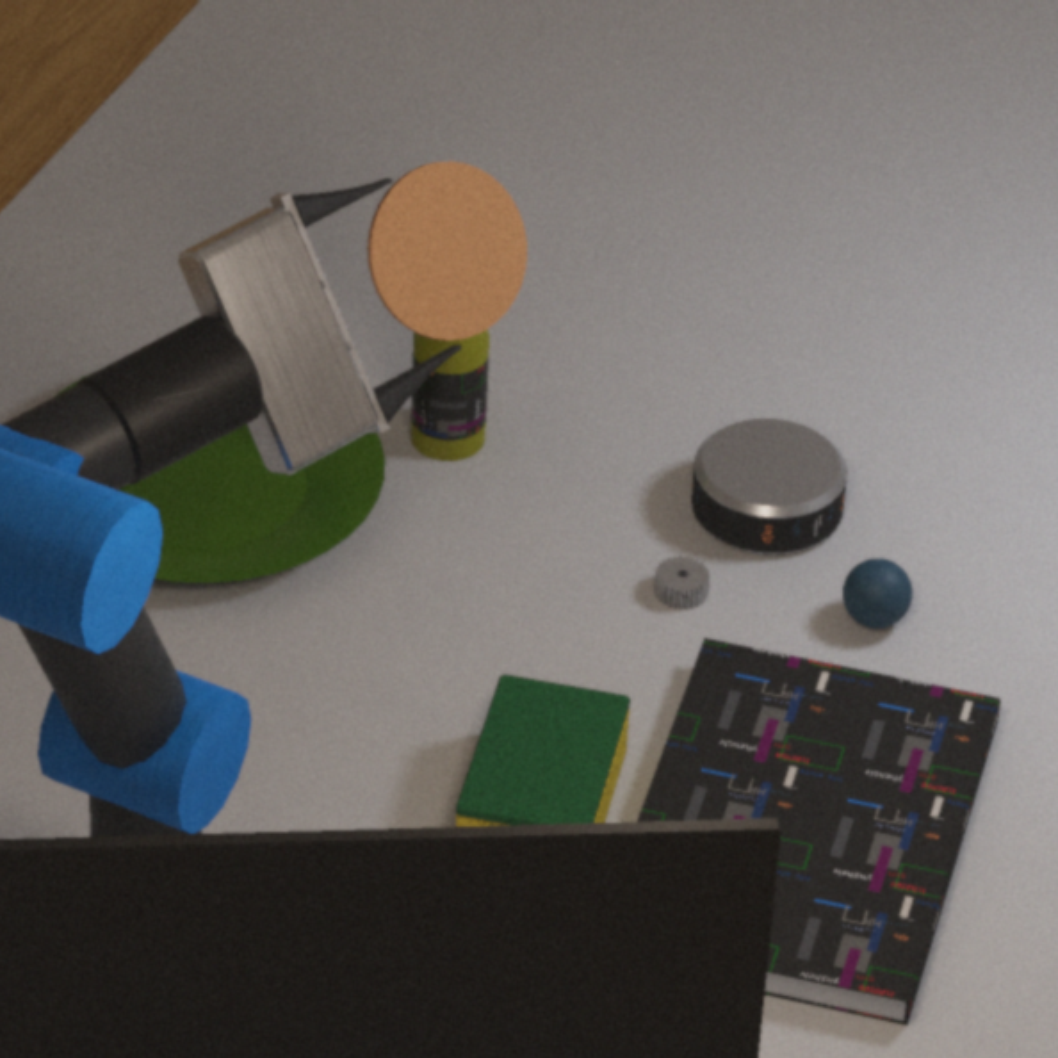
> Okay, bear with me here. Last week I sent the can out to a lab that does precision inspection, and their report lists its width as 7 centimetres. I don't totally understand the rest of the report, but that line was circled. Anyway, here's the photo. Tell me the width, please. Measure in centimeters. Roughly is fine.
Using the given value, 7 centimetres.
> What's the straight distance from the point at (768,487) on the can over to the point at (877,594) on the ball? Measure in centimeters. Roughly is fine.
It comes to 8 centimetres.
